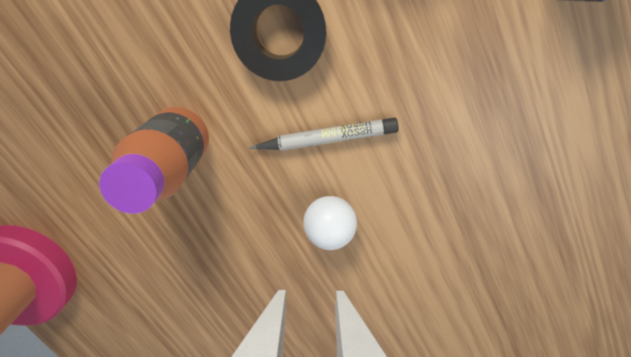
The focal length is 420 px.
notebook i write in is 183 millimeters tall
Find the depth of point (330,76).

287 millimeters from the camera.

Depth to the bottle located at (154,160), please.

Depth: 231 millimeters.

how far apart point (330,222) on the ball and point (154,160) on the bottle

roughly 123 millimeters

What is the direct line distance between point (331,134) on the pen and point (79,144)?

~187 millimeters

